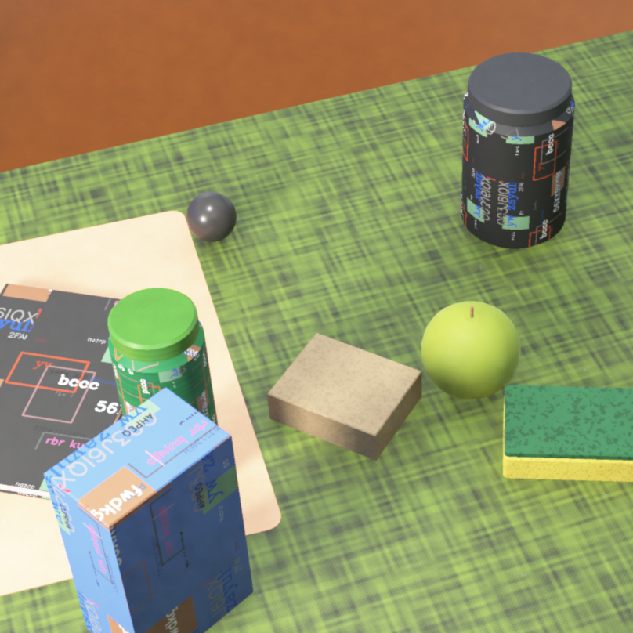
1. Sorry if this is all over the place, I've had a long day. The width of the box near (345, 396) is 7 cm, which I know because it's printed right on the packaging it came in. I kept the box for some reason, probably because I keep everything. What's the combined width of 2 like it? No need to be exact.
14 cm
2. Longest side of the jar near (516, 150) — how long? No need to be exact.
~11 cm
